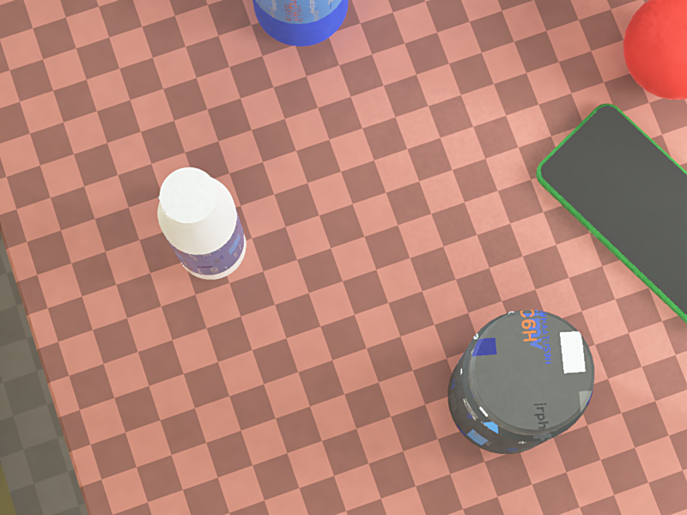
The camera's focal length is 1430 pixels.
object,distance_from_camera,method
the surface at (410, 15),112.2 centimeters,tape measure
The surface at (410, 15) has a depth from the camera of 112.2 centimeters.
